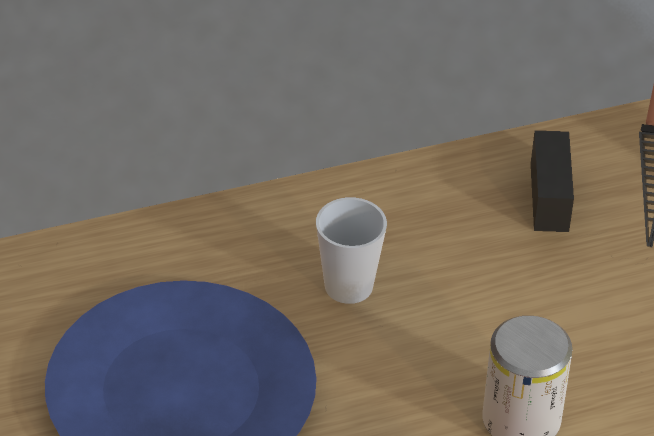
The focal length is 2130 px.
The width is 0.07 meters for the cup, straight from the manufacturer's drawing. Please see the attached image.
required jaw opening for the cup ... 0.07 meters
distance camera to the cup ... 2.35 meters
